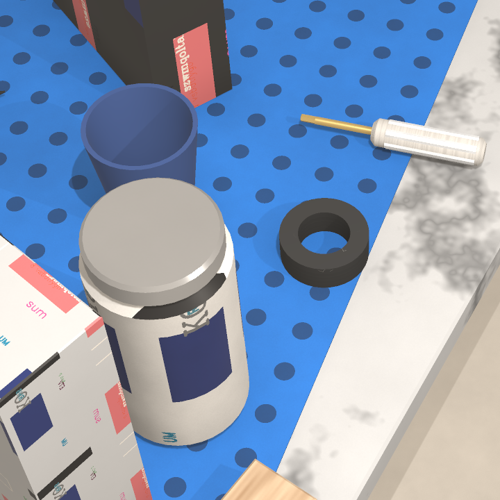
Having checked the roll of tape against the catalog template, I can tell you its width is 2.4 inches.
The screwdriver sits 37.1 inches from the camera.
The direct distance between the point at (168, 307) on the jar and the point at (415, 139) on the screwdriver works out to 12.3 inches.
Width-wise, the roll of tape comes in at 2.4 inches.
